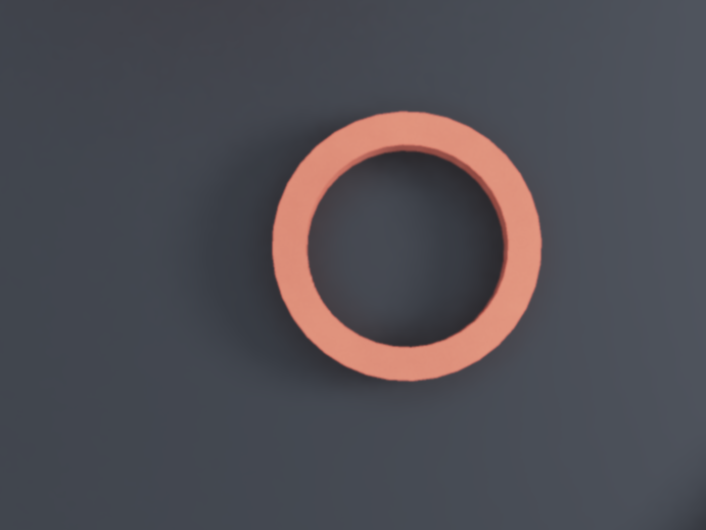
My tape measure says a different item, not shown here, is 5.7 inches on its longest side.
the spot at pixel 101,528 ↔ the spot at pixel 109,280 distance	3.7 inches.
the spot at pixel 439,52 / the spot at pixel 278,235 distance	3.8 inches.
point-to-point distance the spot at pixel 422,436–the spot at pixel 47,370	5.7 inches.
